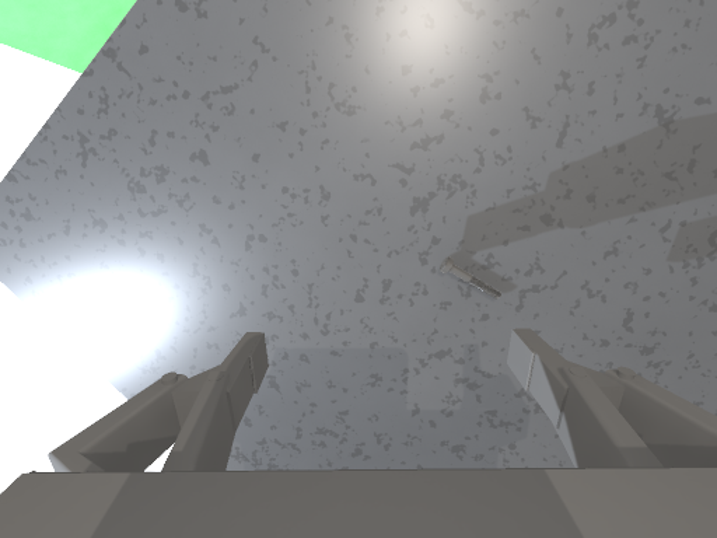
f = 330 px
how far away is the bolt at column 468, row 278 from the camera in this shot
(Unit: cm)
18.4
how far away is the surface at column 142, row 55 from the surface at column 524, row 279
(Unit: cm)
24.5
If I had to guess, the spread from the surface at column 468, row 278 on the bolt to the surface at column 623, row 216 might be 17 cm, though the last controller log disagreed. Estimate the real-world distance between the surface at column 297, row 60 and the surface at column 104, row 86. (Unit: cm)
11.1
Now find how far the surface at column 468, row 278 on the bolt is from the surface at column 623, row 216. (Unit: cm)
8.8
